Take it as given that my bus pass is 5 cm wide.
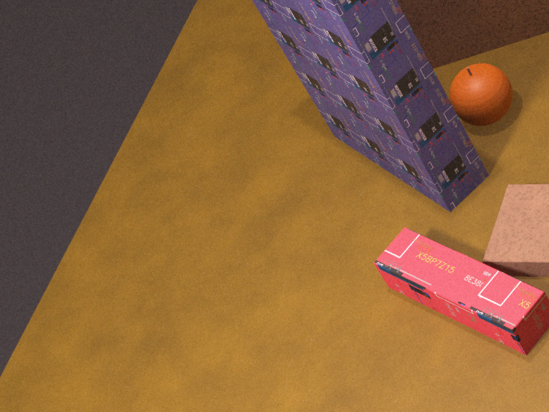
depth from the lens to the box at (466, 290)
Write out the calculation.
Physical size ≈ 5.7 cm
Edges: (451, 317), (479, 262)
Size in the image = √((479 − 451)² + (317 − 262)²) = 62 px
Focal length ≈ 1820 px
Distance = focal length × physical size ÷ size in the image = 1820 × 5.7 ÷ 62 = 167.3 cm
